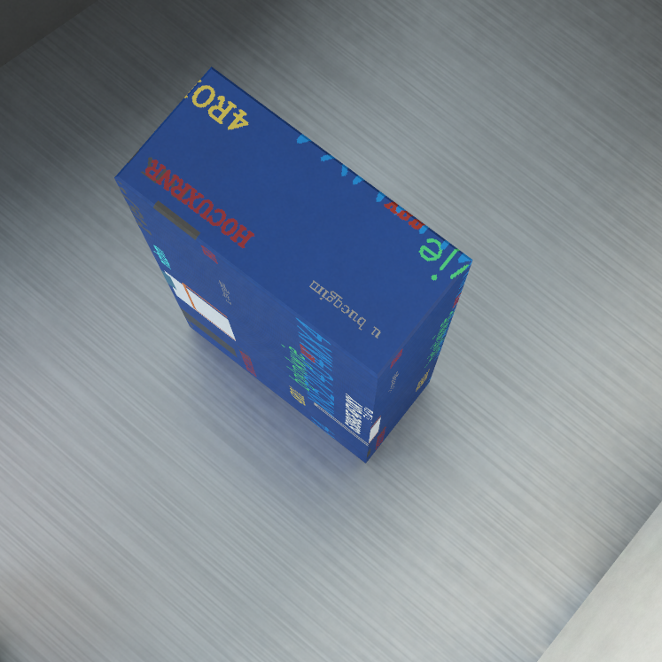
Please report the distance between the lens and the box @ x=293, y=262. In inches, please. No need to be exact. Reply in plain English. Roughly 12 inches from the viewpoint.
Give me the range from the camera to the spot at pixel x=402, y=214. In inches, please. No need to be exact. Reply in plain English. Roughly 12 inches.
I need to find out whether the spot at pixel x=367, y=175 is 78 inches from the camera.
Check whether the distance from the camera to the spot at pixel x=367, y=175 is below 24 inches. Yes
